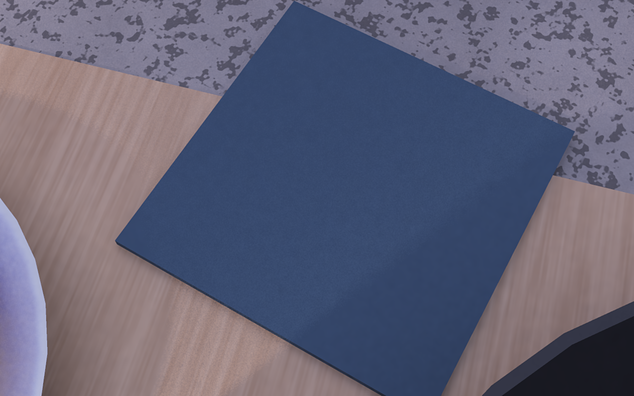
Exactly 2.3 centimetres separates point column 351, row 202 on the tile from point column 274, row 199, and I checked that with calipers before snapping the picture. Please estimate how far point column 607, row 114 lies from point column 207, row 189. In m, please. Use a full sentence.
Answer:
In the real scene, point column 607, row 114 and point column 207, row 189 are separated by 0.129 m, point to point.
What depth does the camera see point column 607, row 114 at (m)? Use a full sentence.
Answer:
Point column 607, row 114 is at a depth of 0.257 m.
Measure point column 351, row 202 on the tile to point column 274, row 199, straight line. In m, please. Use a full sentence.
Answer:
A string stretched from point column 351, row 202 on the tile to point column 274, row 199 would measure 0.023 m.
